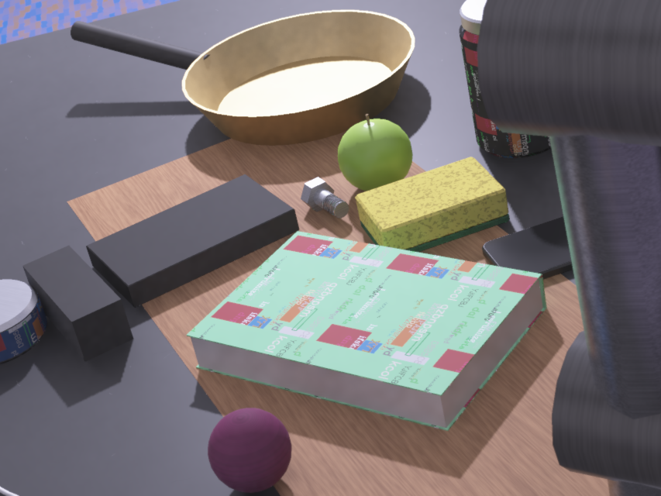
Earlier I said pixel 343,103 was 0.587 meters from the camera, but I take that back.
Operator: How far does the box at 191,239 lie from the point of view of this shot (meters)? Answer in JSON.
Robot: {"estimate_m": 1.273}
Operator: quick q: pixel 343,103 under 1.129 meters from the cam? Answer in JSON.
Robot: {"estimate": false}
